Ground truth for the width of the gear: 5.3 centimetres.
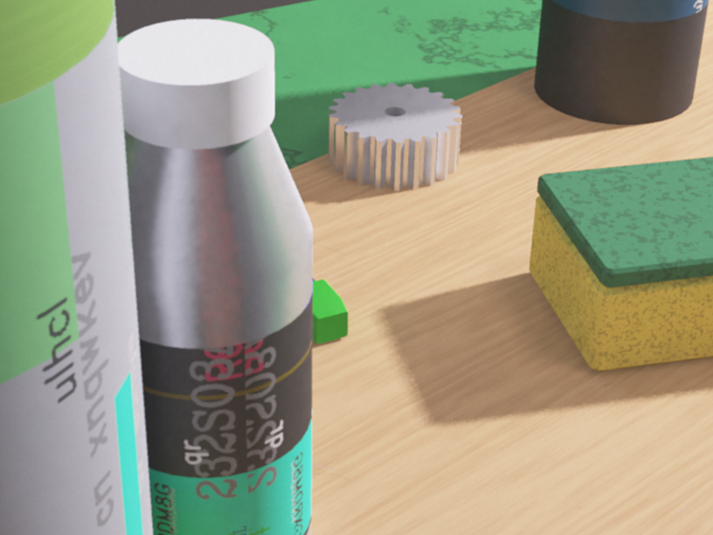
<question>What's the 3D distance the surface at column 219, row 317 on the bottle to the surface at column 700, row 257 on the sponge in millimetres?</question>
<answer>201 millimetres</answer>
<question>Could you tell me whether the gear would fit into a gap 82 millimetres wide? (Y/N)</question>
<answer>Y</answer>
